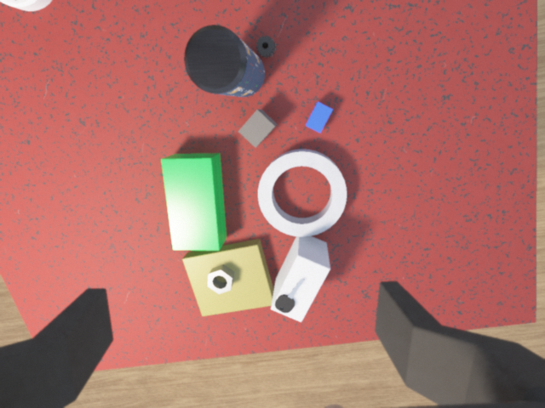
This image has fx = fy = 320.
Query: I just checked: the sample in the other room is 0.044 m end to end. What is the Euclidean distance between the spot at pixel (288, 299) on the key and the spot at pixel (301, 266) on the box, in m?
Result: ~0.045 m
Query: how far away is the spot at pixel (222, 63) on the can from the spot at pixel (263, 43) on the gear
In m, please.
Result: ~0.126 m
